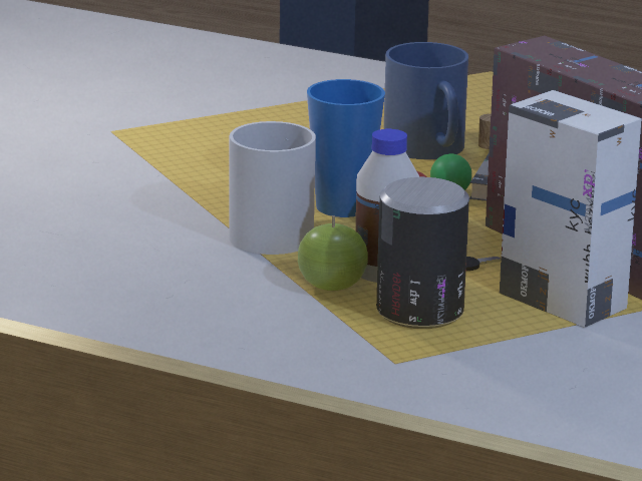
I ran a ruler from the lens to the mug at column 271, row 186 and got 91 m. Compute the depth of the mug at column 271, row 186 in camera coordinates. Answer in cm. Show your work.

91 m can't be right, so I'll go by the picture.
True size ≈ 12.4 cm
Endpoints: (271, 254), (273, 121)
Size in pixels = √((273 - 271)² + (254 - 121)²) = 133 px
Focal length ≈ 2350 px
Depth = focal length × true size / size in pixels = 2350 × 12.4 / 133 = 219.1 cm
